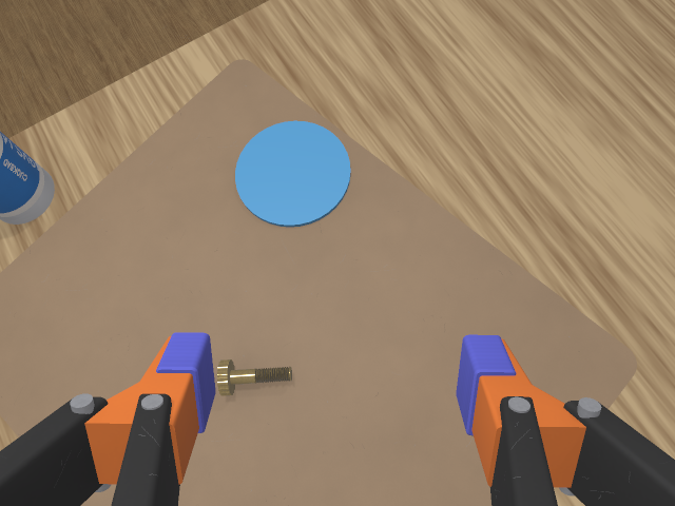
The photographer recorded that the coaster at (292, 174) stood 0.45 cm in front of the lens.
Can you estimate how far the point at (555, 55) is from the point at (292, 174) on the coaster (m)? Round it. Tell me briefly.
approx 0.24 meters
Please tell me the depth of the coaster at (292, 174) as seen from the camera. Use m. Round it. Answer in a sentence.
It looks closer to 0.45 meters, so I'd double-check that 0.45 cm.
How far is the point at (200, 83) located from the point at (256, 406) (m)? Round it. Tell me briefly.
Just about 0.27 meters.
